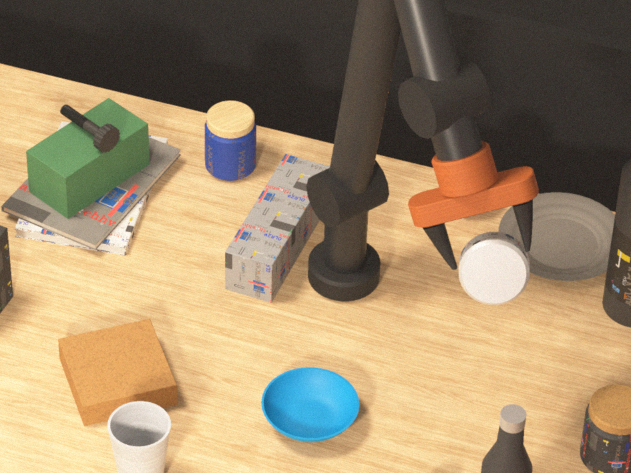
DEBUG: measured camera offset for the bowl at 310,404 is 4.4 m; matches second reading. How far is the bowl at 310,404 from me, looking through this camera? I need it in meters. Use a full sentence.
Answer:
Along the camera's viewing axis, the bowl at 310,404 is 4.4 m out.
